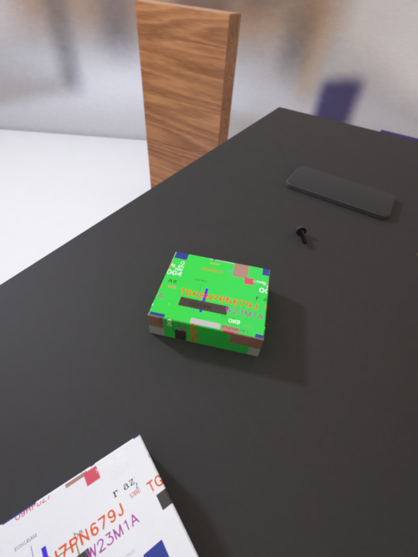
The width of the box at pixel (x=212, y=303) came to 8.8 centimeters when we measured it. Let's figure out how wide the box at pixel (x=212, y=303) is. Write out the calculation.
Actual size = 8.8 cm (from the question)
So the width is 8.8 cm.
